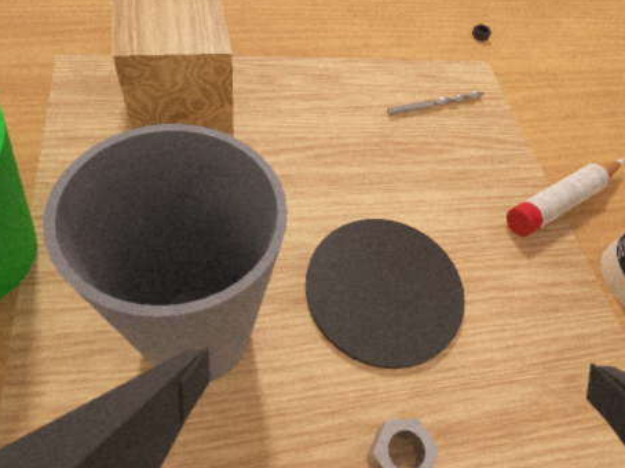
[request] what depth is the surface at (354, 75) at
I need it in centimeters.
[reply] 35 centimeters
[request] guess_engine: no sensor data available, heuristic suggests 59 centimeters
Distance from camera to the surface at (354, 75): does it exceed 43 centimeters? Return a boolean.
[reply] False
